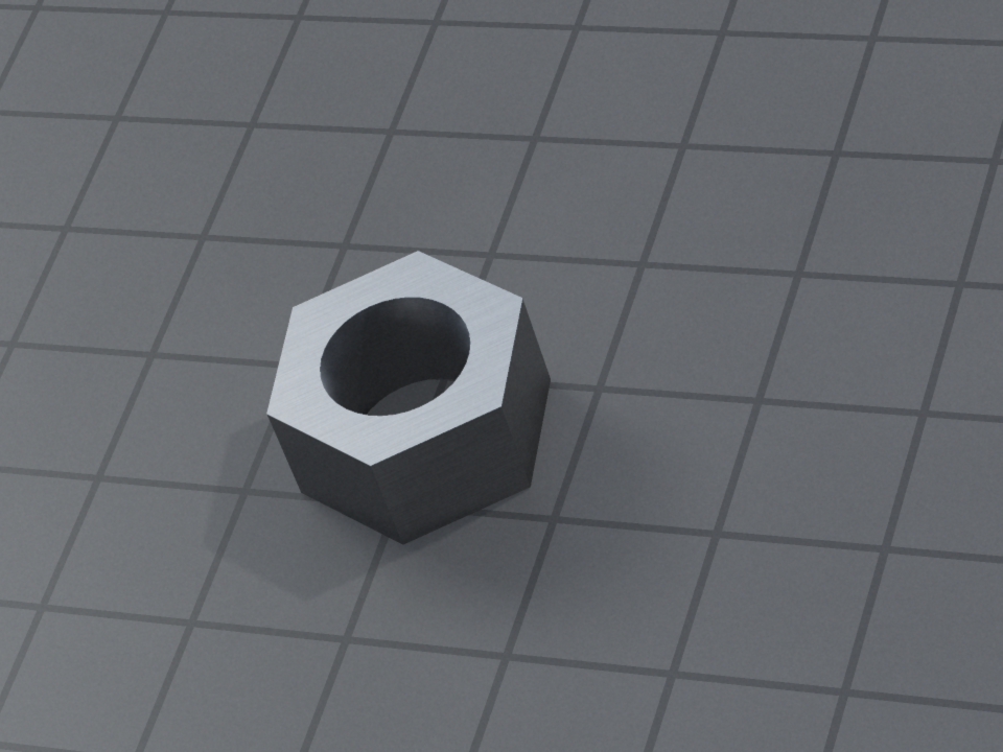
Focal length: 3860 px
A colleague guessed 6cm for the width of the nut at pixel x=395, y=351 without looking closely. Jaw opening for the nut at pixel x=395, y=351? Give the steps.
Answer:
Depth ≈ 61.4 cm
Edge pixels: (284, 455), (536, 340)
Size in the image = sqrt((536 - 284)^2 + (455 - 340)^2) = 277 px
Actual size = depth * size in the image / focal length = 61.4 * 277 / 3860 = 4.4 cm
